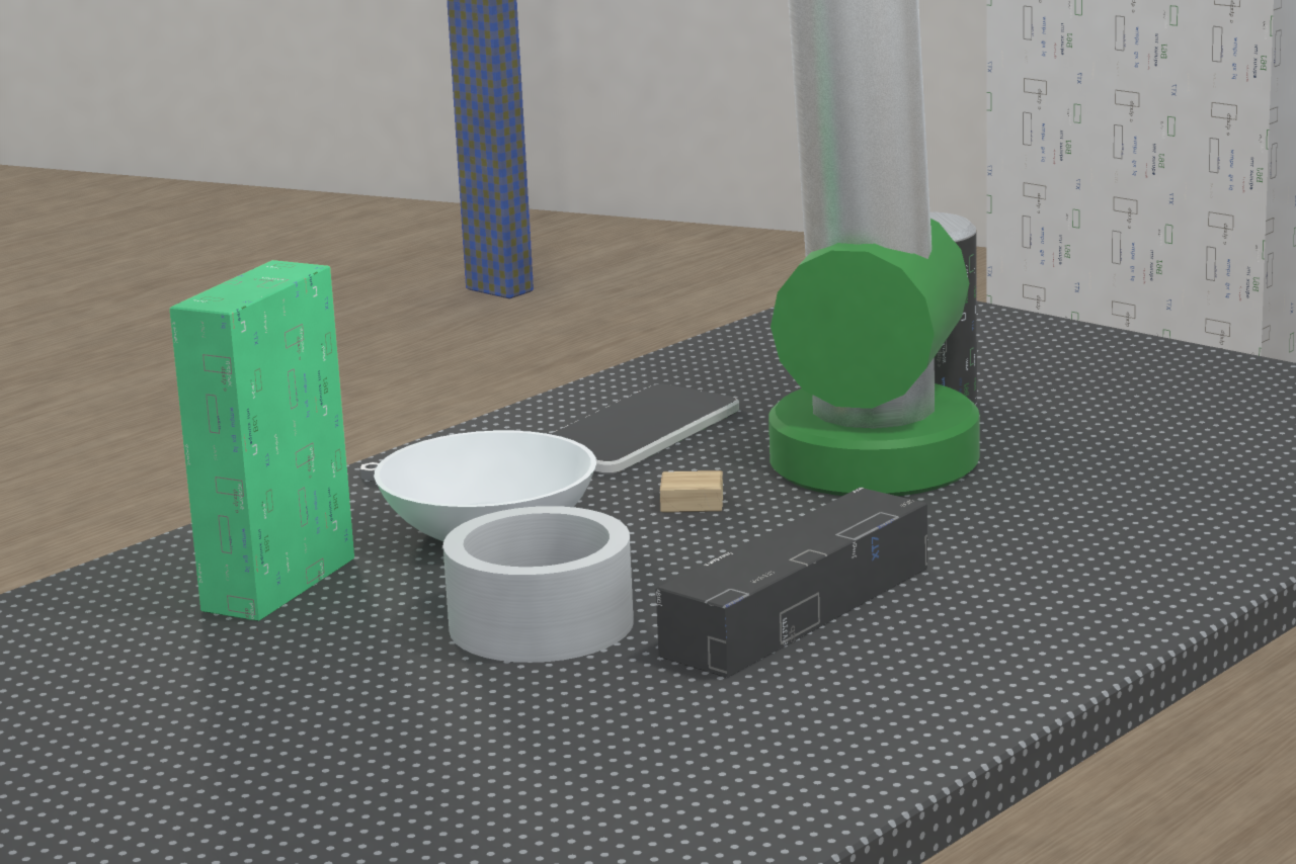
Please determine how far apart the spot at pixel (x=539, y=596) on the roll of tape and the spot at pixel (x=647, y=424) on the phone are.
~0.35 m

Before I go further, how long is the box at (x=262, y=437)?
0.18 m end to end.

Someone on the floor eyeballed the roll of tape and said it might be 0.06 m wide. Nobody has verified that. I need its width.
Around 0.09 m across.

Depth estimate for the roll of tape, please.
Roughly 1.35 m from the viewpoint.

